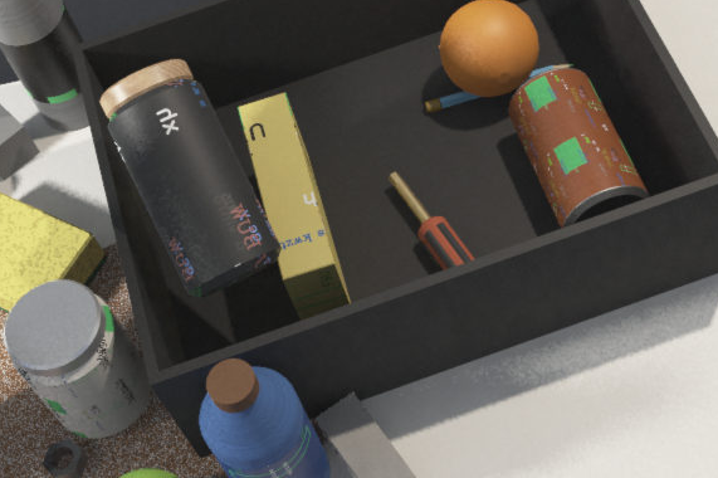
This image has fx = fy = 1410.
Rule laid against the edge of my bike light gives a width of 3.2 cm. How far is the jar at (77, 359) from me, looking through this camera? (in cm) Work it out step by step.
Actual size ≈ 6.9 cm
Edge pixels: (37, 391), (119, 325)
Size in pixels = √((119 - 37)² + (391 - 325)²) = 105 px
Depth = focal length · actual size / size in pixels = 1410 · 6.9 / 105 = 92.7 cm
